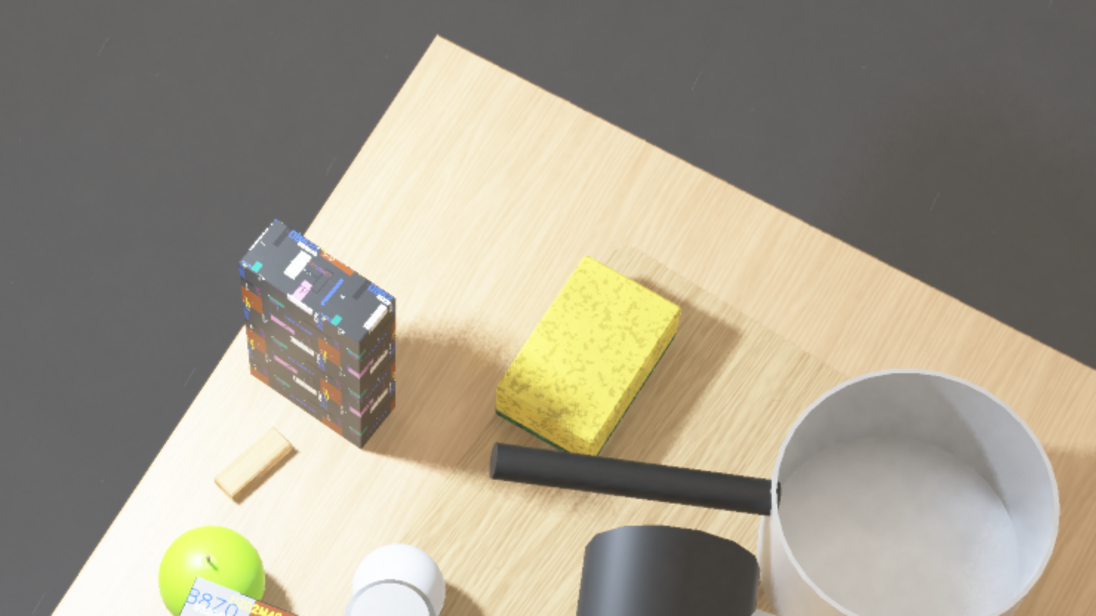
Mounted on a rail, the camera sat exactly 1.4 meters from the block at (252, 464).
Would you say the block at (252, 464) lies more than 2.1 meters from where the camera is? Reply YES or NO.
NO
